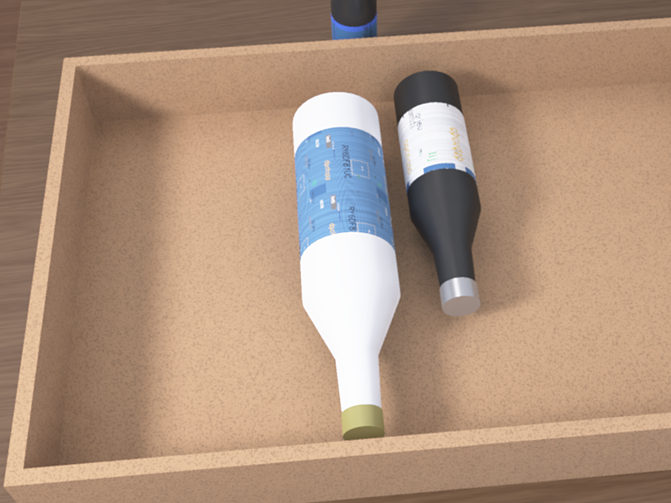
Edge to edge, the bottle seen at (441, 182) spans 5.8 cm.
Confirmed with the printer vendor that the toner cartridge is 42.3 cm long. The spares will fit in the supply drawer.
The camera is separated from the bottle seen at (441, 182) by 79.5 cm.
